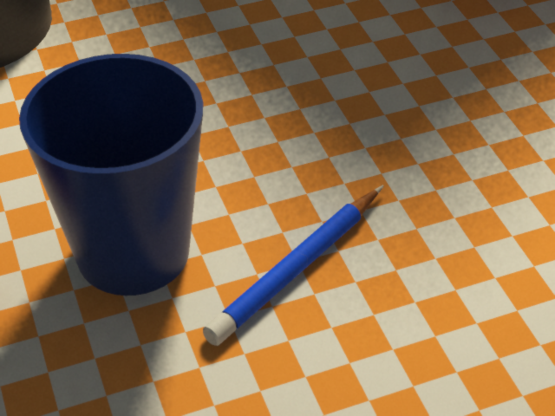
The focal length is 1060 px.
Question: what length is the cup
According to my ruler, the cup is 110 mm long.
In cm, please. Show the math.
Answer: Physical size = 11.0 cm, as given
There's nothing to calculate: the length is 11.0 cm.
